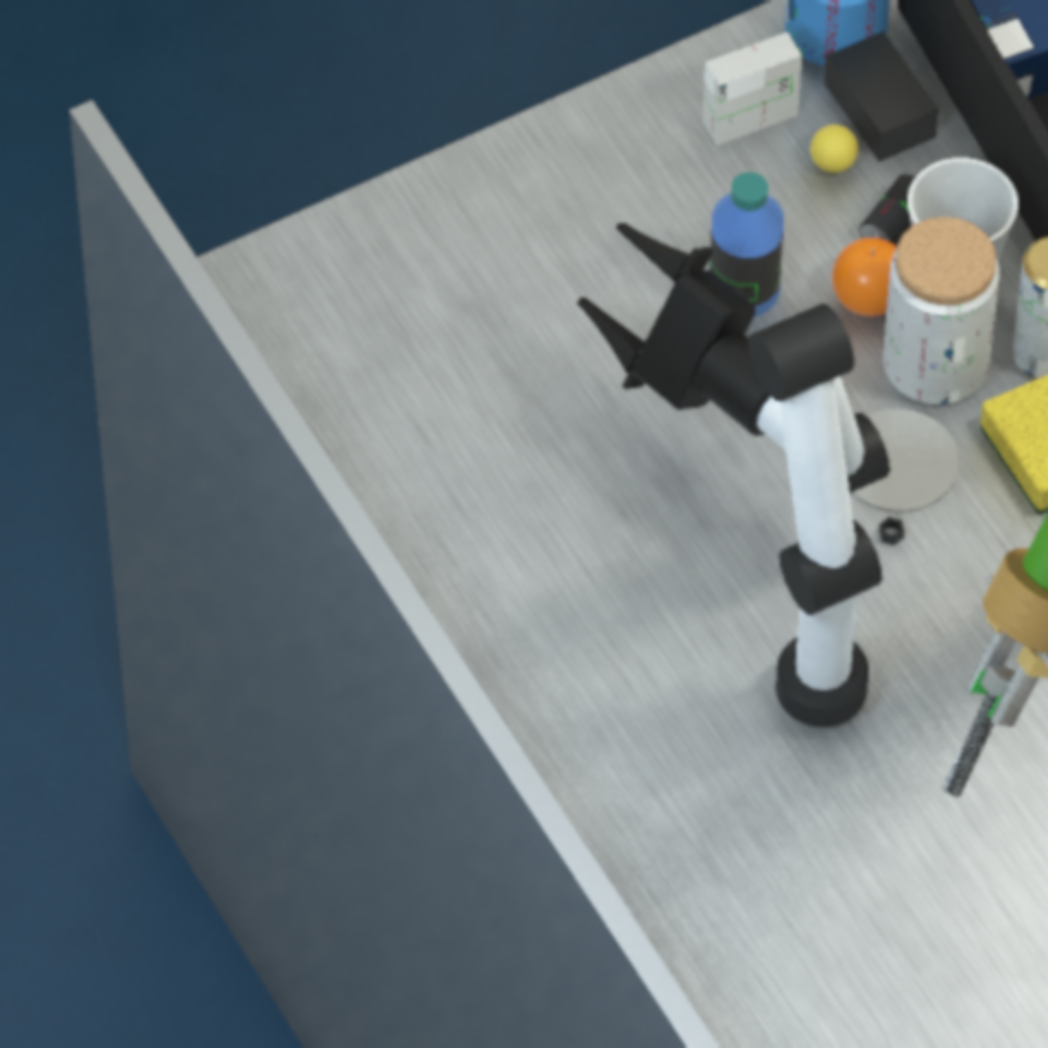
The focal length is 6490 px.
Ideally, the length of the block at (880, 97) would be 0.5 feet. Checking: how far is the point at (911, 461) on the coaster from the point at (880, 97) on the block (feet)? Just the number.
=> 1.1
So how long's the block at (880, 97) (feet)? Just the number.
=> 0.3
